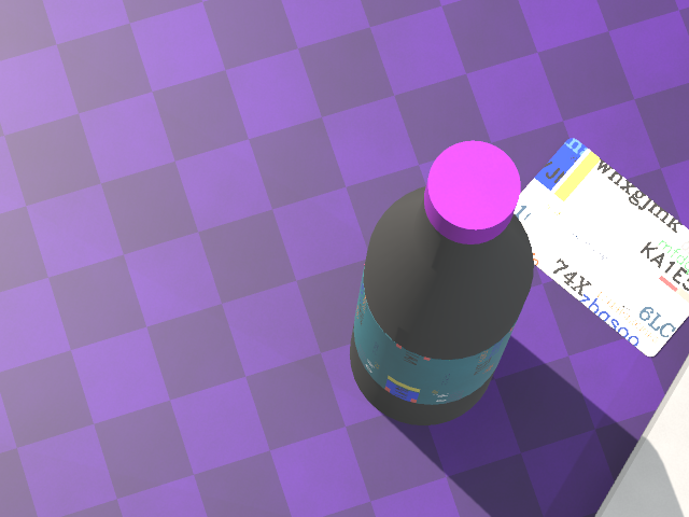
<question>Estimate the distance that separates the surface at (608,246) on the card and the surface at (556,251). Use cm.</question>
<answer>Approximately 2.2 cm</answer>
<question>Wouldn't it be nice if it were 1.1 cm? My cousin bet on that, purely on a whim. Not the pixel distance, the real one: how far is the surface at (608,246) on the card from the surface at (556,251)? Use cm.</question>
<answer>Approximately 2.2 cm</answer>
